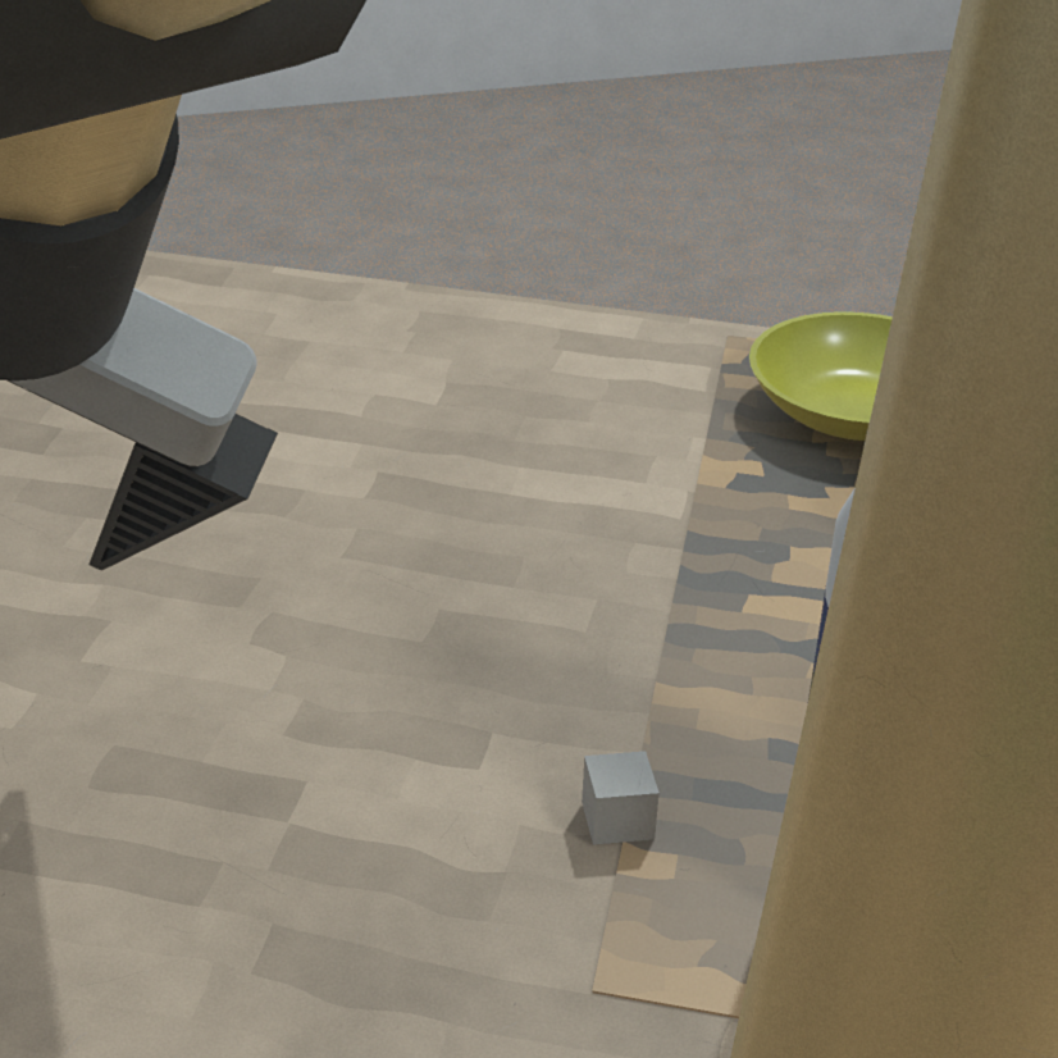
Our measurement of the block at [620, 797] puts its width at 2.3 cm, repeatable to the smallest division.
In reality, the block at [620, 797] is 2.3 cm wide.
